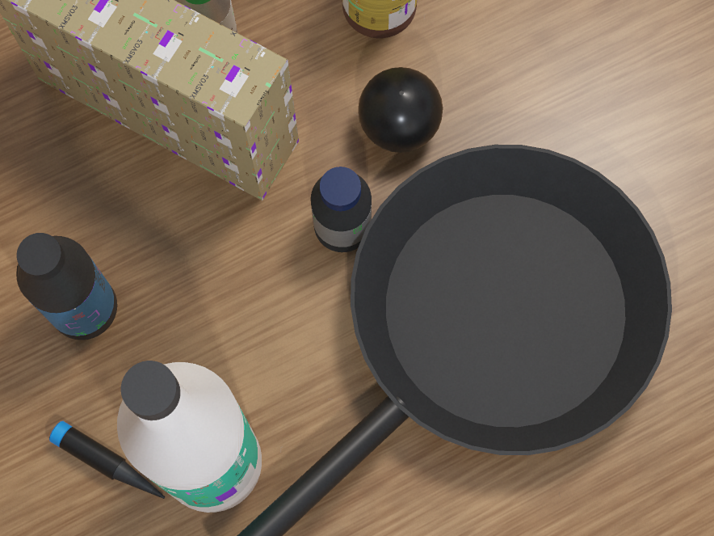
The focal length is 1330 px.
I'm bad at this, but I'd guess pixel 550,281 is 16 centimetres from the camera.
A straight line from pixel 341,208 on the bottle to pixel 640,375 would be 25.3 centimetres long.
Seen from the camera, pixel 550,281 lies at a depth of 104 centimetres.
